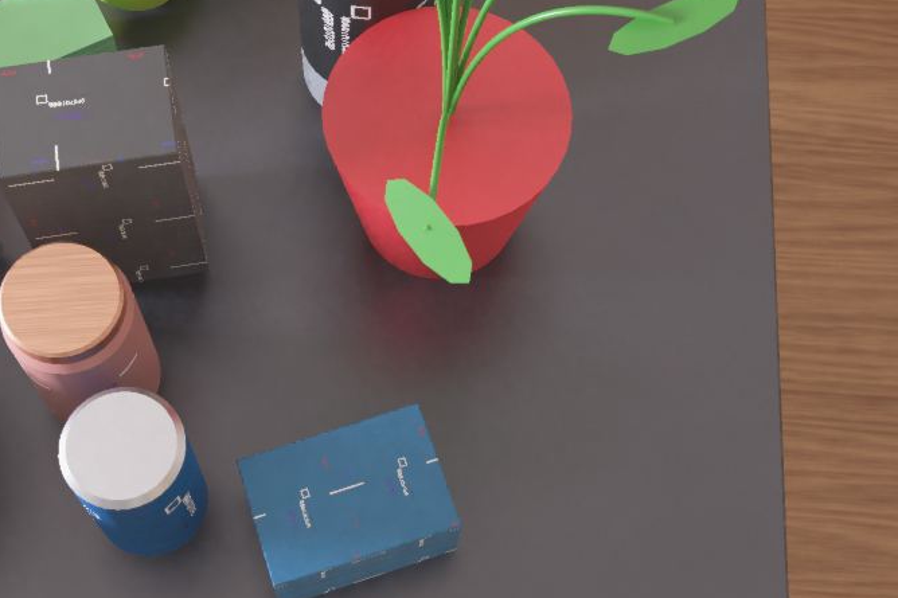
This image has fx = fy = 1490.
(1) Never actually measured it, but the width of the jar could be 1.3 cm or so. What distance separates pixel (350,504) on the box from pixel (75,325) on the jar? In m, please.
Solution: 0.179 m.
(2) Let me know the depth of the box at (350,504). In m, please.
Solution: 0.821 m.
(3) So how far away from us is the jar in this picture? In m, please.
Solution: 0.784 m.
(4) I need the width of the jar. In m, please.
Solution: 0.069 m.
